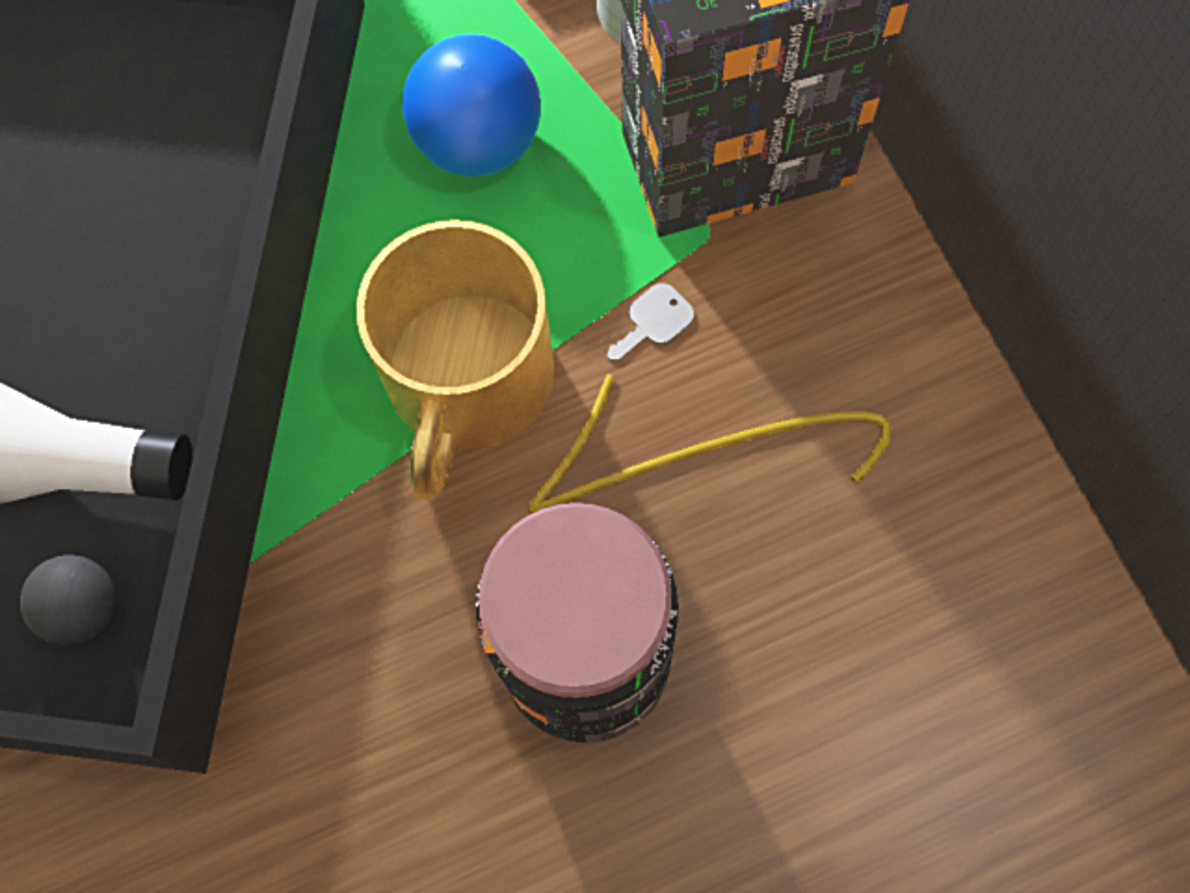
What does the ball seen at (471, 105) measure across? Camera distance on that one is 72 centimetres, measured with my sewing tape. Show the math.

Depth = 72.0 cm (as stated)
Edges: (404, 105), (540, 105)
Span in the image = 540 − 404 = 136 px
Focal length ≈ 1420 px
Actual span = depth × span in the image ÷ focal length = 72.0 × 136 ÷ 1420 = 6.9 cm
